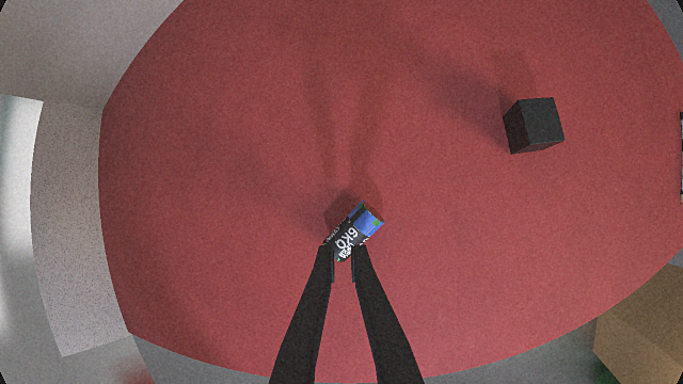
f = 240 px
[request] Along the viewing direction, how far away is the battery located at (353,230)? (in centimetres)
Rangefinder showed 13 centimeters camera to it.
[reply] According to the information above, 13 centimeters.
